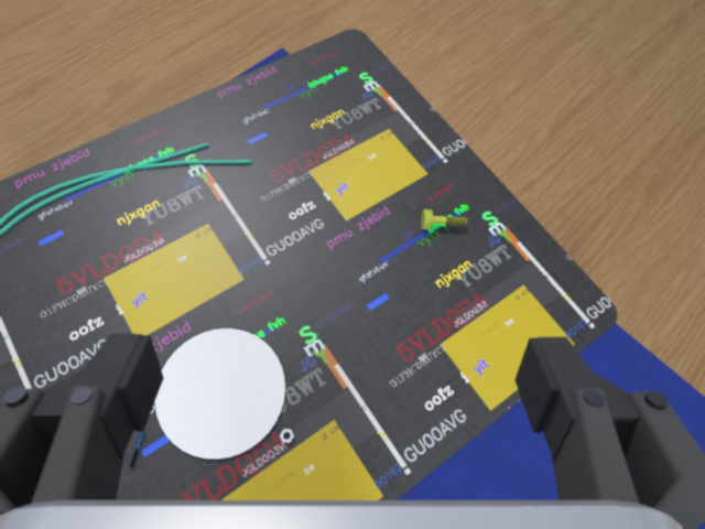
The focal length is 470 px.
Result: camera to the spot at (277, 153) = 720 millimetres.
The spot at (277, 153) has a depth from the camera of 720 millimetres.
